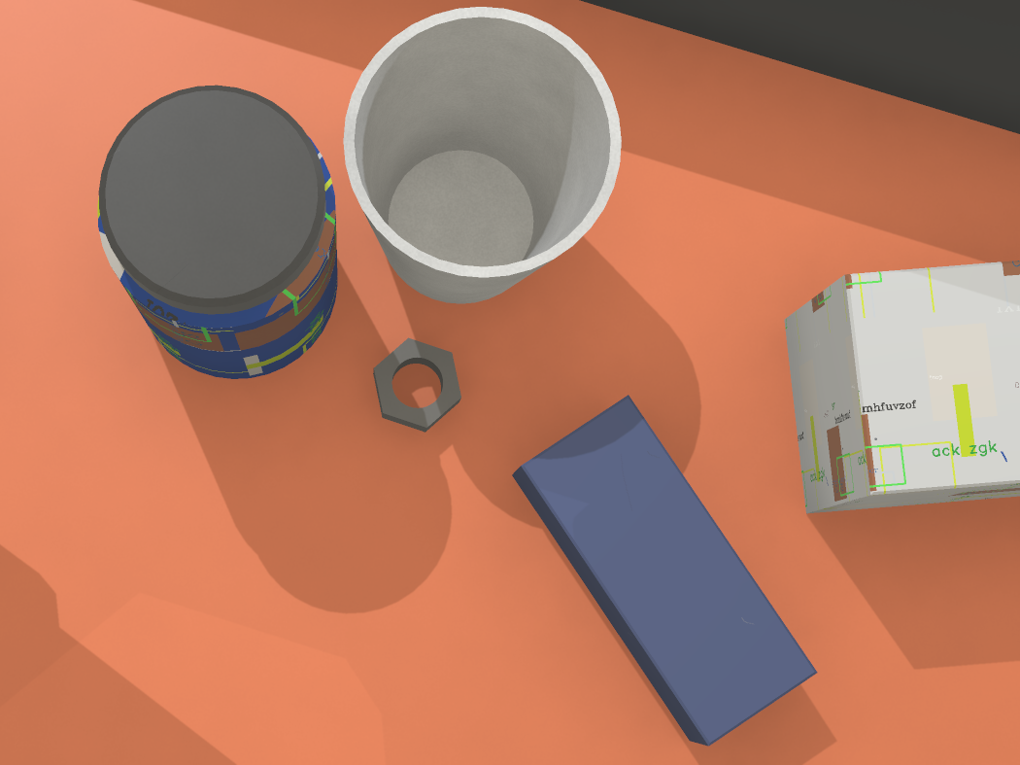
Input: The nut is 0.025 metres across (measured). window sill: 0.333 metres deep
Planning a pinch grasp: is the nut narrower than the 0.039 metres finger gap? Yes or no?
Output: yes
